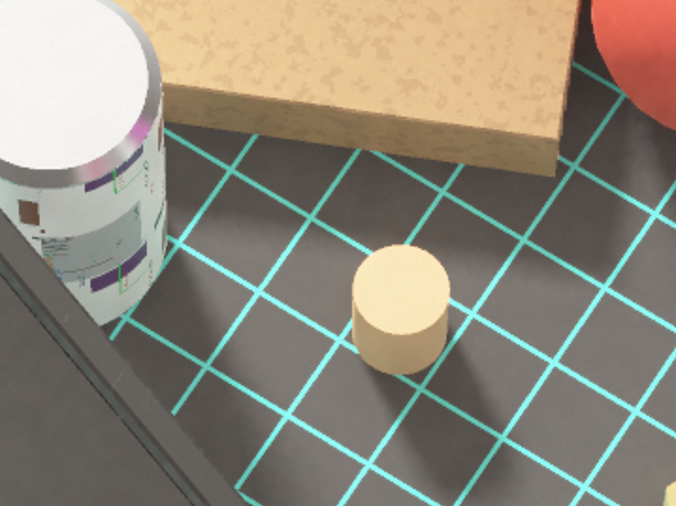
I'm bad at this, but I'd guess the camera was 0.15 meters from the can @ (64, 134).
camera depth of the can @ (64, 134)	1.98 meters.
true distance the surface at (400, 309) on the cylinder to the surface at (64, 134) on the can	0.13 meters.
